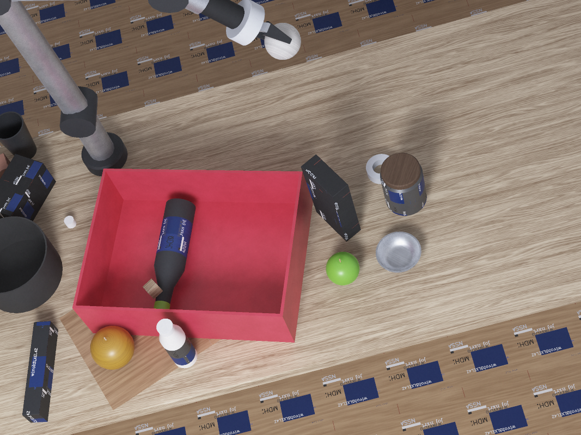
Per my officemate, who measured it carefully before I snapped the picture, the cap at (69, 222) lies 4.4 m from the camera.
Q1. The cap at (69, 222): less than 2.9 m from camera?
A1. no

